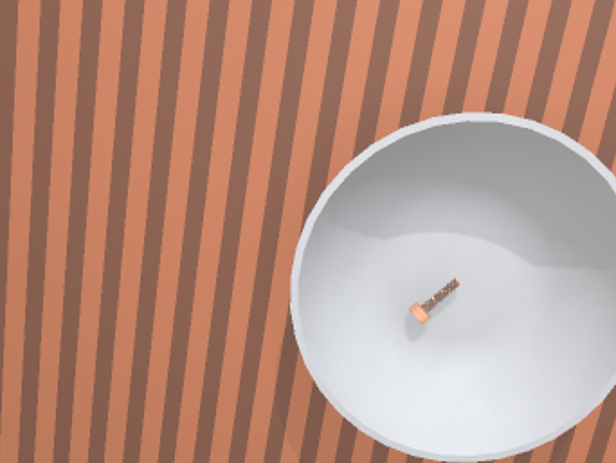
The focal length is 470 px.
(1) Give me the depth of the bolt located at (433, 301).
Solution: I'd estimate 7.9 inches.
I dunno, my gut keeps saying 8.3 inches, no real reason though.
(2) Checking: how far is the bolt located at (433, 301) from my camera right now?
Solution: About 7.9 inches.
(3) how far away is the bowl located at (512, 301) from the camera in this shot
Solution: Around 7.9 inches.
